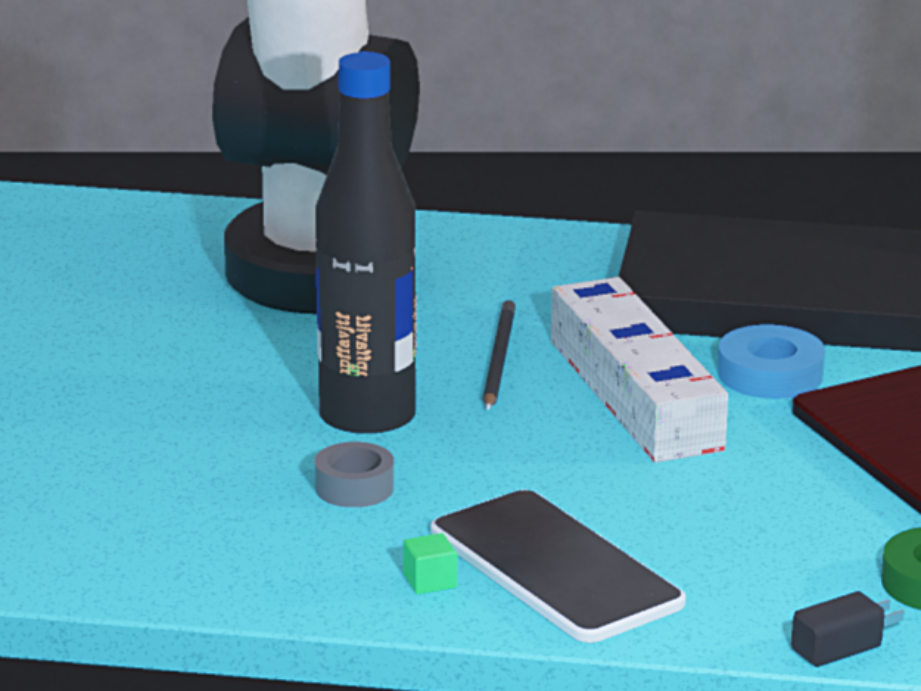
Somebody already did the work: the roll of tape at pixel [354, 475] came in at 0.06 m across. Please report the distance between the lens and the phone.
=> 2.31 m from the camera.
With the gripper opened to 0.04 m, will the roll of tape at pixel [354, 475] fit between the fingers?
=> no
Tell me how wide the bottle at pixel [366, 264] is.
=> 0.08 m
